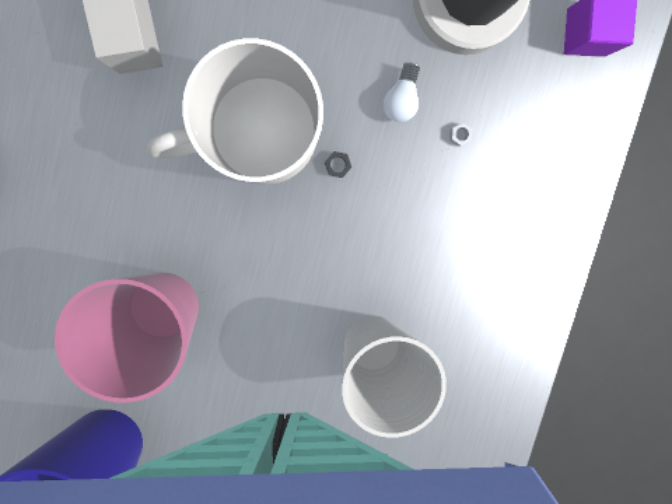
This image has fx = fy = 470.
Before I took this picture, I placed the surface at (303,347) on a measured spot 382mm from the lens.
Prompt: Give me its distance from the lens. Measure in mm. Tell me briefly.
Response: Depth: 382mm.

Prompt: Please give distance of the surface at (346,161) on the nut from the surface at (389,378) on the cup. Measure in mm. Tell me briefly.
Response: 170mm

